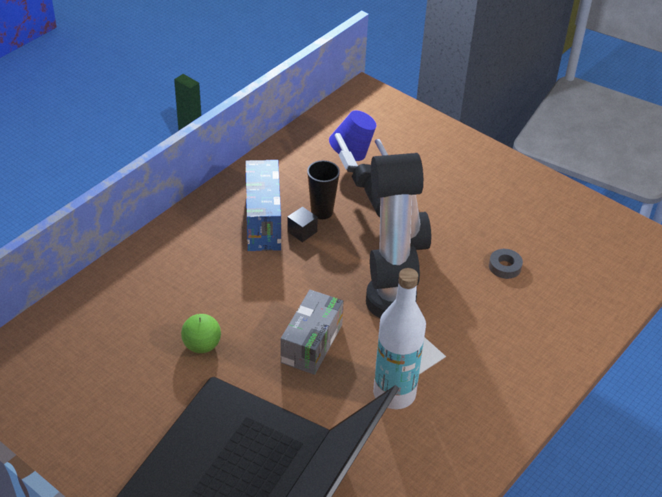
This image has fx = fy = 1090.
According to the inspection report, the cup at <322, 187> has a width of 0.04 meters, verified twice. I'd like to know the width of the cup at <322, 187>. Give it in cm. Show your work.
Real span ≈ 4.0 cm (from the question)
There's nothing to calculate: the width is 4.0 cm.
